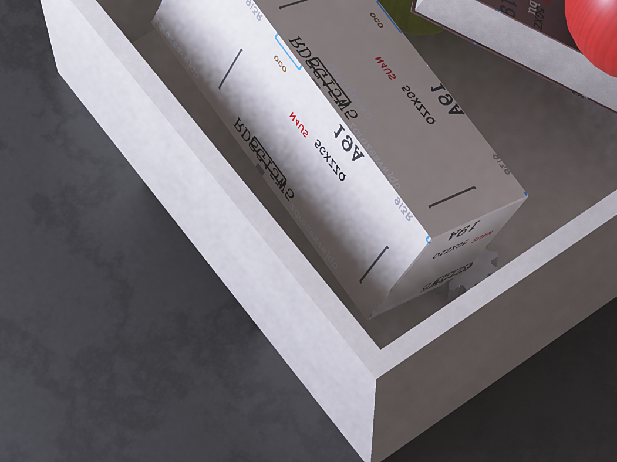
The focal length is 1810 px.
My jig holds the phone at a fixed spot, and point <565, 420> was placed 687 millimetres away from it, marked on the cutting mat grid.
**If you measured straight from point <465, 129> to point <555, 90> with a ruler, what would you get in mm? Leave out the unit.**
102

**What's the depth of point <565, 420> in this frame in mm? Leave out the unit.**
687

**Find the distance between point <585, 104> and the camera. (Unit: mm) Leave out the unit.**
749

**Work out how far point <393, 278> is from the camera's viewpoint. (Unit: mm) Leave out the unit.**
648

